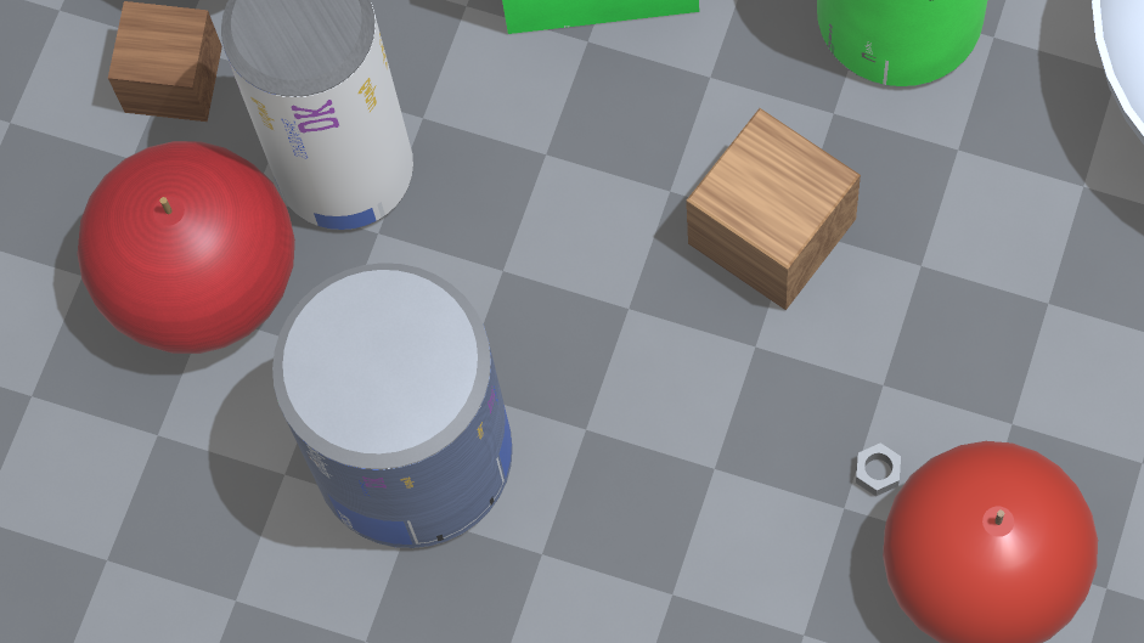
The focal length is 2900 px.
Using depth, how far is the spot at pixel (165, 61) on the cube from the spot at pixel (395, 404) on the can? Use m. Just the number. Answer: 0.207
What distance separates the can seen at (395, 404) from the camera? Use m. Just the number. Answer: 0.979
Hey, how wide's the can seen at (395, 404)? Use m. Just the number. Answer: 0.071
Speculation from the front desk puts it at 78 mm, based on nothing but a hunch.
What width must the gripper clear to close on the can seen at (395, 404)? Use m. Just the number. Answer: 0.071
